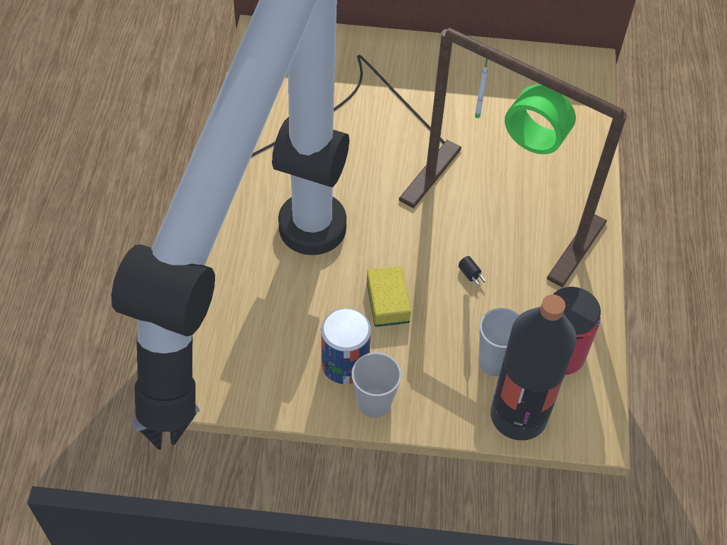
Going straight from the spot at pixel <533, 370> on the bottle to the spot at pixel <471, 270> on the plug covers 0.3 m.
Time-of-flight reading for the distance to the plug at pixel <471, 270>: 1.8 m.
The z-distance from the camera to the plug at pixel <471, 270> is 1.8 m.
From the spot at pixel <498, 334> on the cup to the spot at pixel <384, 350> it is 0.2 m.
